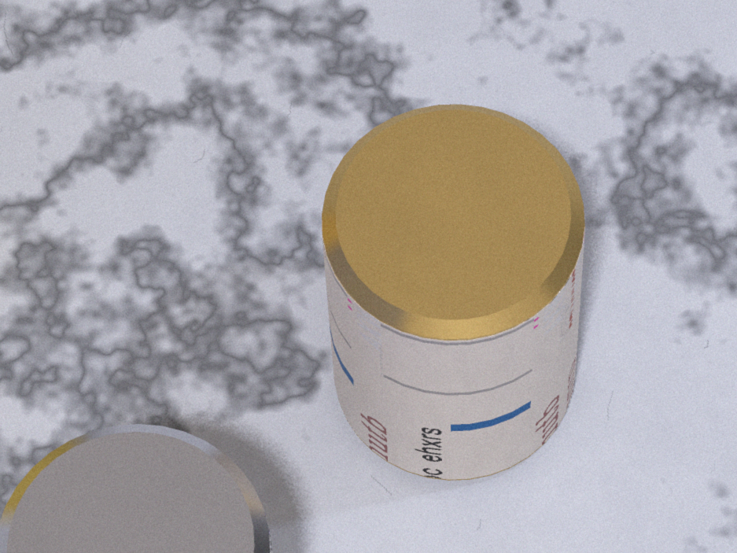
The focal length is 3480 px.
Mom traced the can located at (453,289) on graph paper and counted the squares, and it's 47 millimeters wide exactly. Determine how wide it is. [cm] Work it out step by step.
Actual span ≈ 4.7 cm, as given
Answer: 4.7 cm
